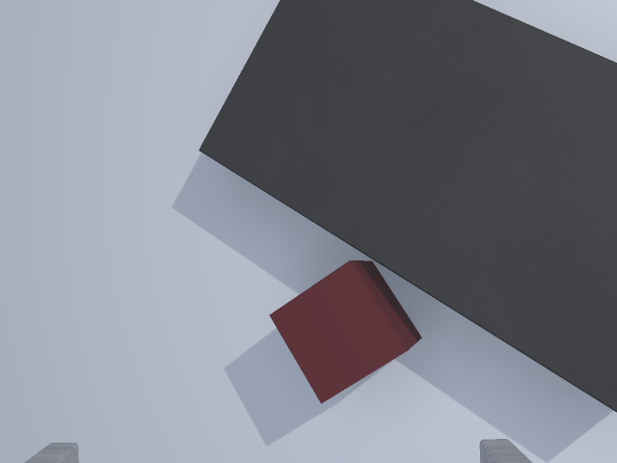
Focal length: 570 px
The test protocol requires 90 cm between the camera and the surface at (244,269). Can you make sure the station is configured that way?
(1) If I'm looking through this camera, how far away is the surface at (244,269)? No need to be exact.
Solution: About 32 cm.
